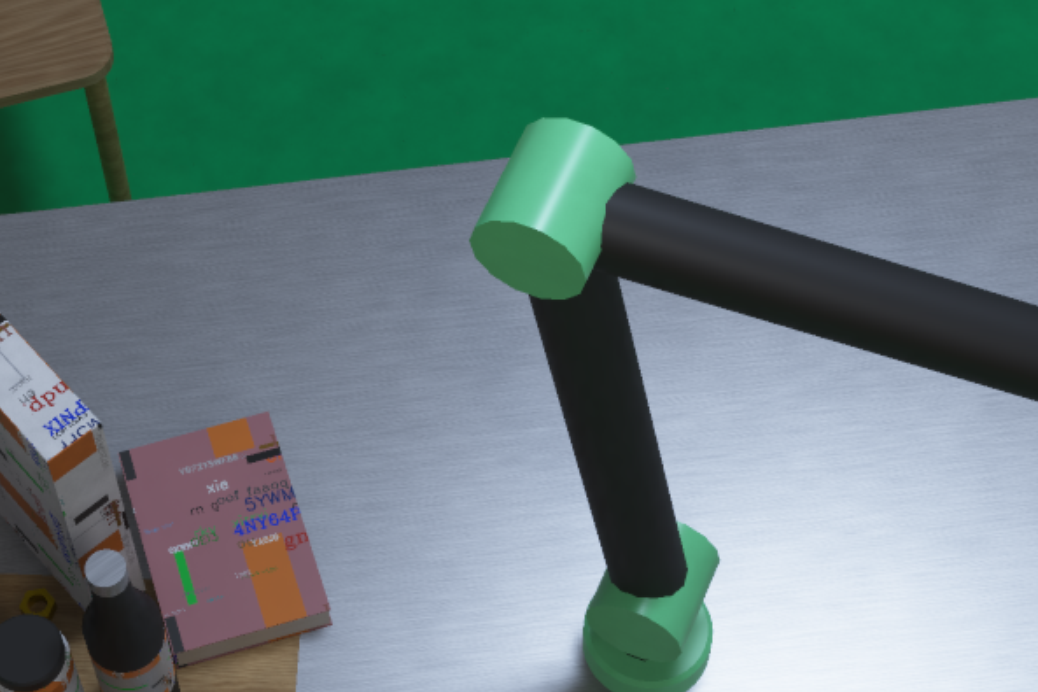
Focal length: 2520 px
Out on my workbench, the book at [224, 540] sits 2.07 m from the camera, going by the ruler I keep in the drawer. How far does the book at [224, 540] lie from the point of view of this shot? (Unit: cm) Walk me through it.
Distance from the camera ≈ 207.0 cm (as stated)
Answer: 207.0 cm
